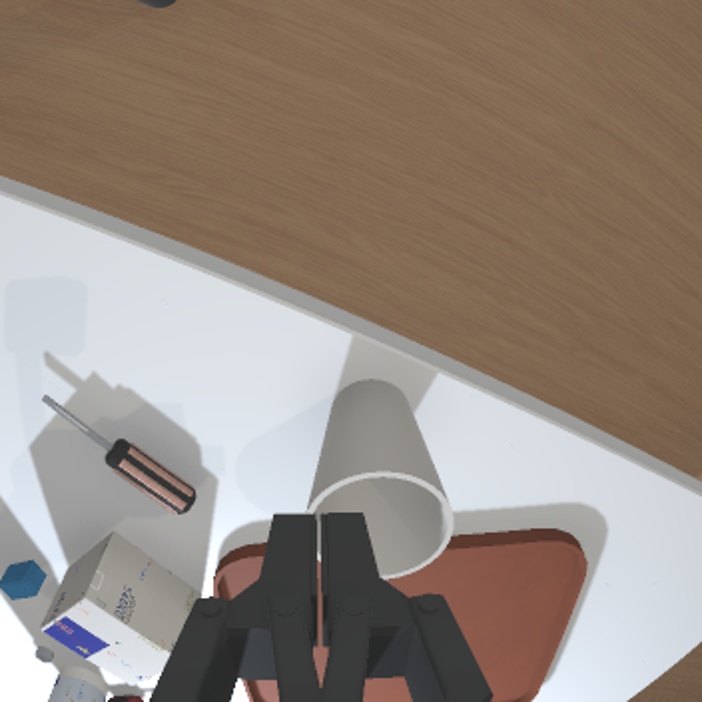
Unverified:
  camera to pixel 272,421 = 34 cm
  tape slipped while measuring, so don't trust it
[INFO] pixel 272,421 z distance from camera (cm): 35.1
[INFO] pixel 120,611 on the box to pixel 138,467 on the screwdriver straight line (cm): 11.5
